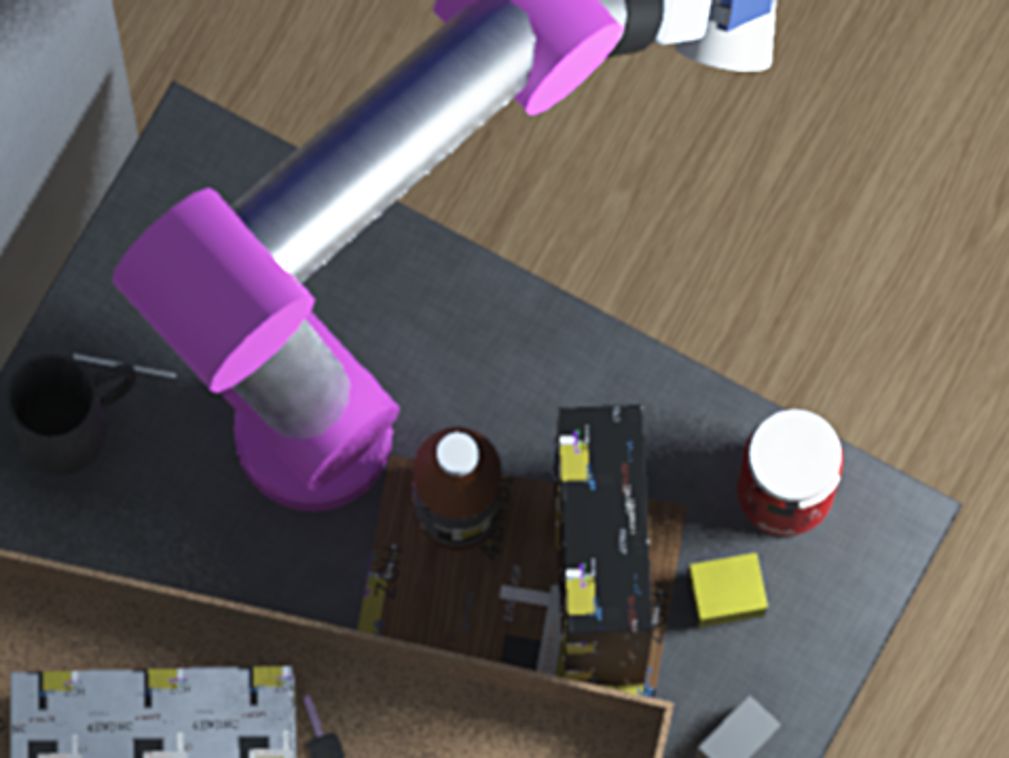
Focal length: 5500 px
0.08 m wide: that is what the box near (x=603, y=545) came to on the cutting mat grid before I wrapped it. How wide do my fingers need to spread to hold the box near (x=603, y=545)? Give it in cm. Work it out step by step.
True size ≈ 8.0 cm (from the question)
So the width is 8.0 cm.
